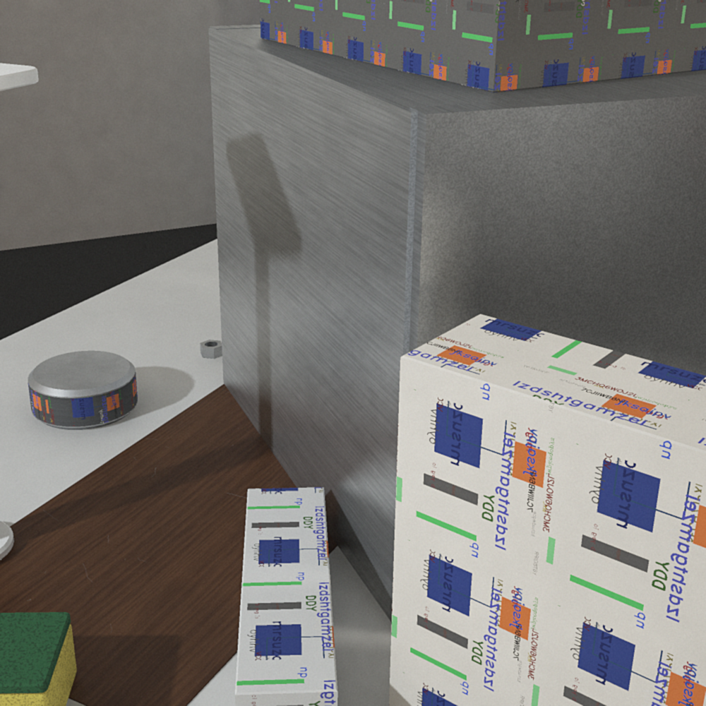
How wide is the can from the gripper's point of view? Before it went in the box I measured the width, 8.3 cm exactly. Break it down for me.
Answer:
Real size = 8.3 cm, as given
Answer: 8.3 cm
